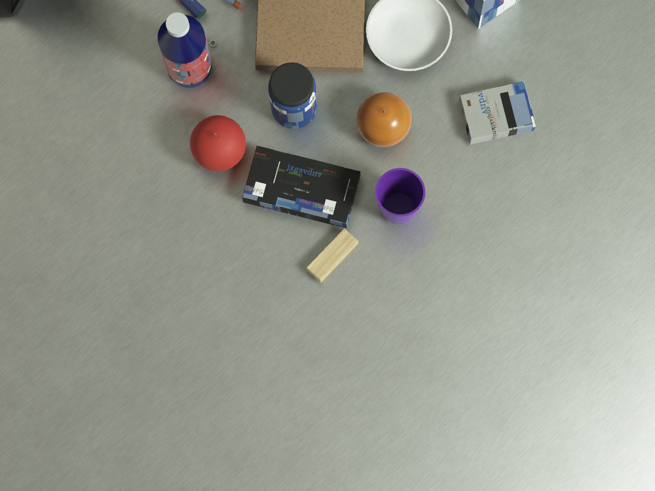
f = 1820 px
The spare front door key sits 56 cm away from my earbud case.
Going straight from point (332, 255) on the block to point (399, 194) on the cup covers 13 cm.
